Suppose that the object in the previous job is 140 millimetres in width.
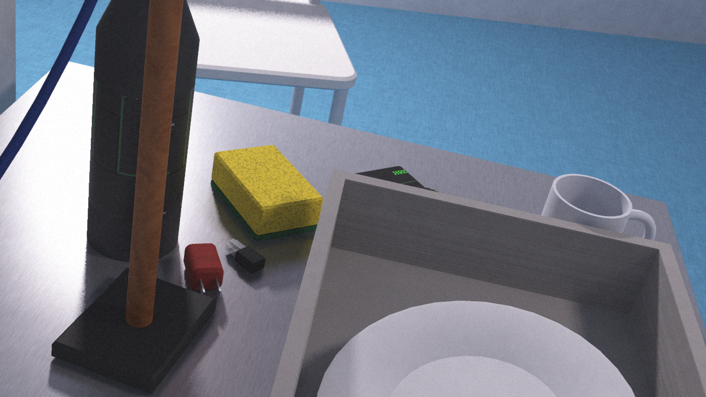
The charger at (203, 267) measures 27 millimetres across.
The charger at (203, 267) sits 720 millimetres from the camera.
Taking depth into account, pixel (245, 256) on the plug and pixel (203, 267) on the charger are 51 millimetres apart.
